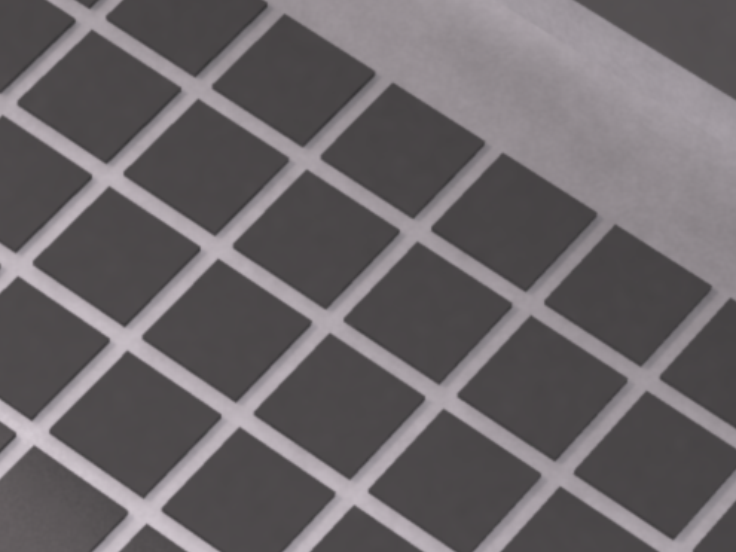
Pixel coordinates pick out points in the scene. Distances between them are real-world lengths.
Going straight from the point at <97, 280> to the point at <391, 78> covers 5.3 centimeters.
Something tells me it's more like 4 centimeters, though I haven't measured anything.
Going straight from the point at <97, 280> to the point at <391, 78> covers 5.3 centimeters.
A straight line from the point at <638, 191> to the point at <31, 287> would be 8.3 centimeters long.
